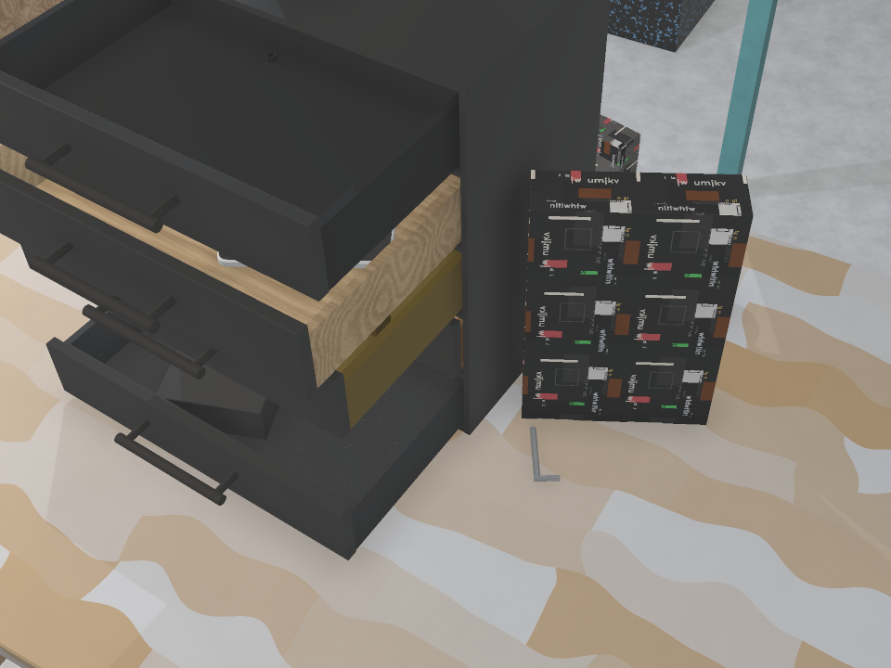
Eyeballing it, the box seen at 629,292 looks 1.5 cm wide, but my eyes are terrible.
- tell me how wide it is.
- 18.8 cm
